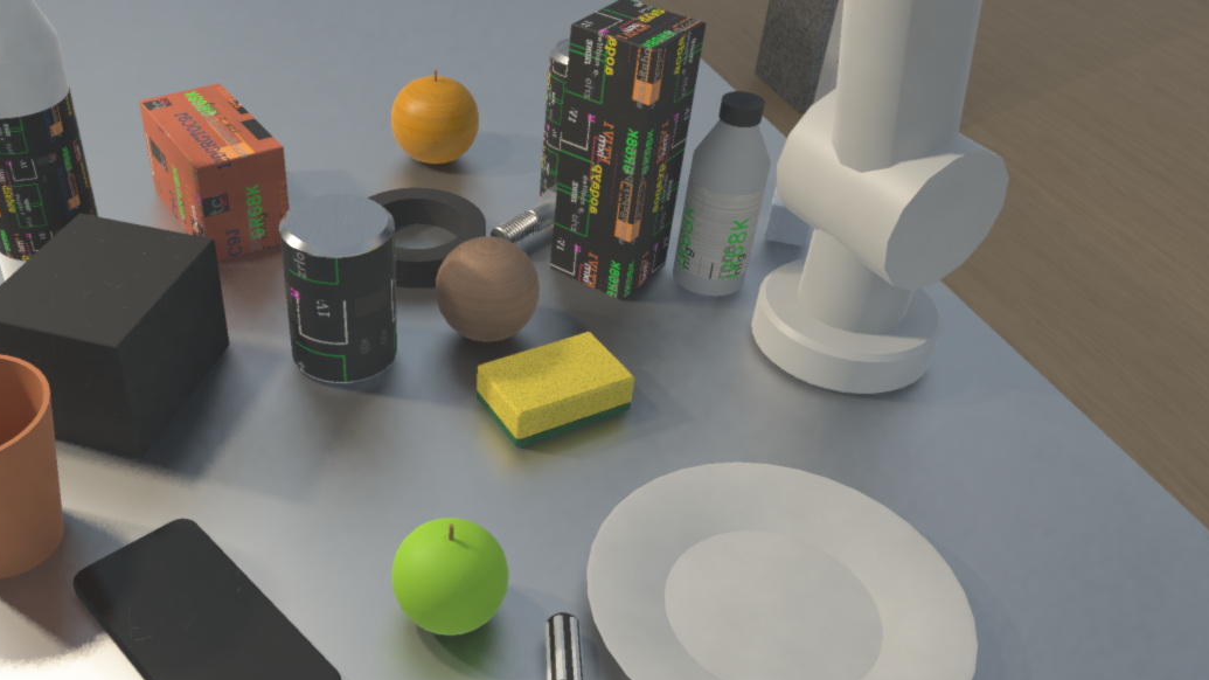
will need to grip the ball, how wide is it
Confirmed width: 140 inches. About 2.8 inches, going by the photo. Is 140 inches a typo?
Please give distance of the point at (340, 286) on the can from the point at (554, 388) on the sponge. Roughly 6 inches.
